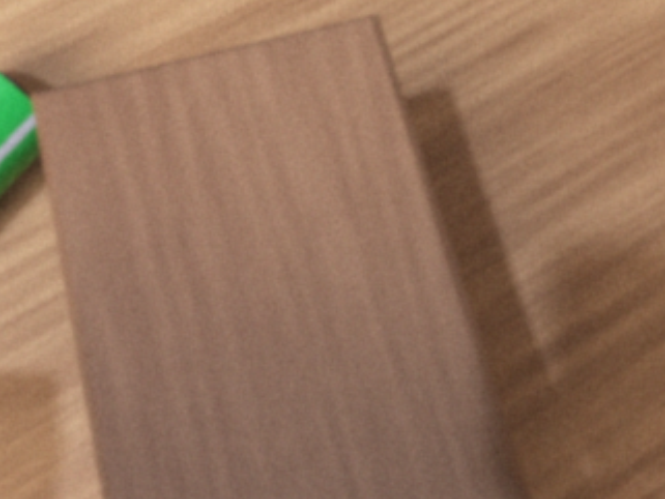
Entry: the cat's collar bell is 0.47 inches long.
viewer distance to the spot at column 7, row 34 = 7 inches.
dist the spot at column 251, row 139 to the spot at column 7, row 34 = 3 inches.
